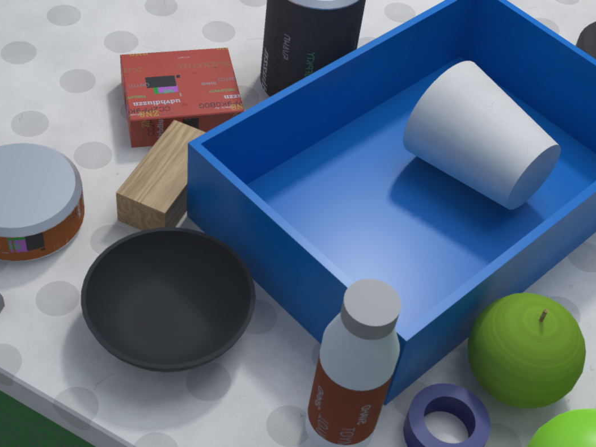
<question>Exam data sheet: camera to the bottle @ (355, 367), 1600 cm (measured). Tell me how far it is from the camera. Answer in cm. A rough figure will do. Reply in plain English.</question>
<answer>Roughly 52 cm. The 1600 cm figure must have the wrong number or unit.</answer>
